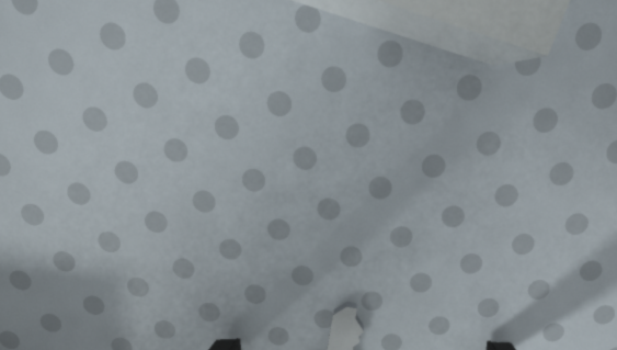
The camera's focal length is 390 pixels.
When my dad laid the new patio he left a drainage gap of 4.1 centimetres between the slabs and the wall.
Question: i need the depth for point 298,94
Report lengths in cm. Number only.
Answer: 9

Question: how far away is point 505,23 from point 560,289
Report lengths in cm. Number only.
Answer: 7

